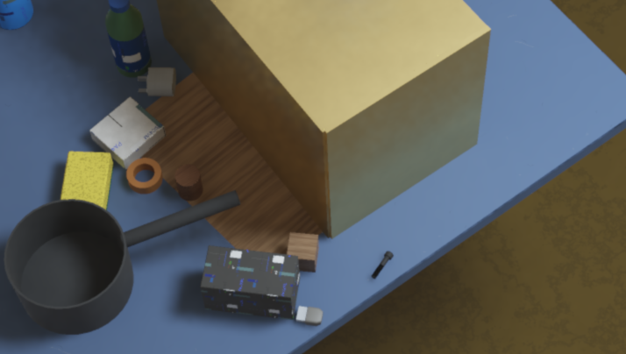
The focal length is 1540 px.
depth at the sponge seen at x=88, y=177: 7.4 ft
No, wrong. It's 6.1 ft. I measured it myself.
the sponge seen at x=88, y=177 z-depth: 6.1 ft
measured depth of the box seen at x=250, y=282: 5.7 ft
